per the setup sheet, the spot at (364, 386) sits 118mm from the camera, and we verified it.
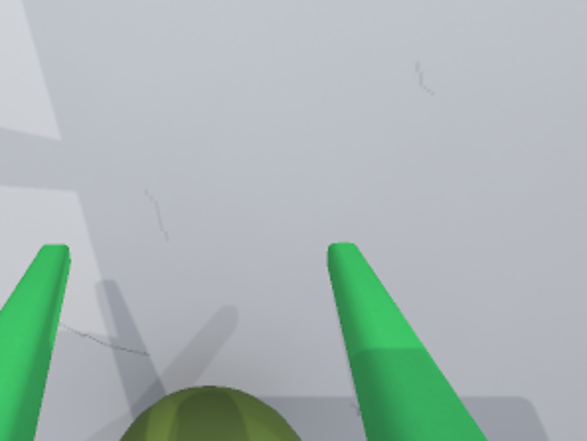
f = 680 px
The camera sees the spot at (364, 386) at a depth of 118mm.
